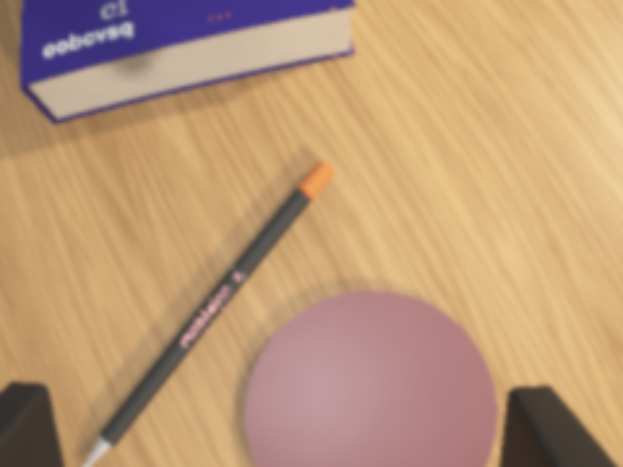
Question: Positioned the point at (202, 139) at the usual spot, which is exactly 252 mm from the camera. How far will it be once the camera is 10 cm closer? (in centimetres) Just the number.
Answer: 15.2

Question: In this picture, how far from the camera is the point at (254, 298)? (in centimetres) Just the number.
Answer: 23.3

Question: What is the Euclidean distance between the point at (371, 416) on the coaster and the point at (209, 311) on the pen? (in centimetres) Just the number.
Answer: 6.7

